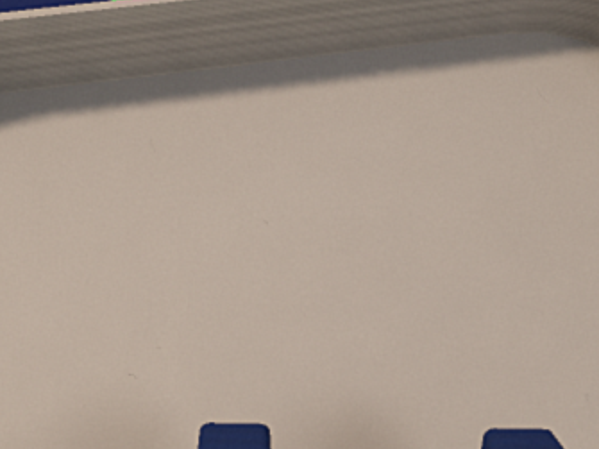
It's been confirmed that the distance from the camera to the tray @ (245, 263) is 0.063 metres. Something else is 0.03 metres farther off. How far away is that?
Going by the figure you gave, it's 0.093 metres.
